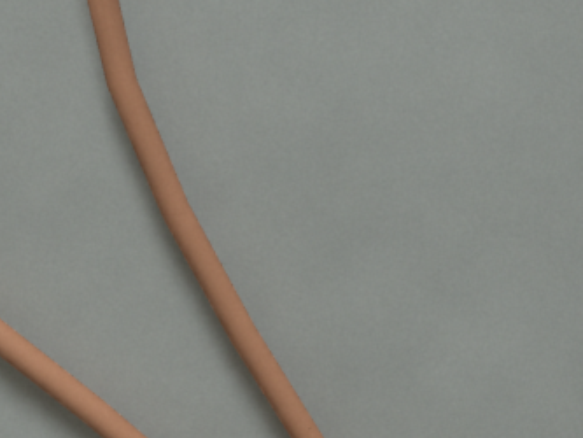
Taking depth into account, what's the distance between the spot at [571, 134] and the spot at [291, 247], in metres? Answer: 0.063 m.
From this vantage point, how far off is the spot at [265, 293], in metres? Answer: 0.195 m.
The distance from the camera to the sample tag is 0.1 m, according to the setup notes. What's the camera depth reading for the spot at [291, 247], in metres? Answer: 0.193 m.
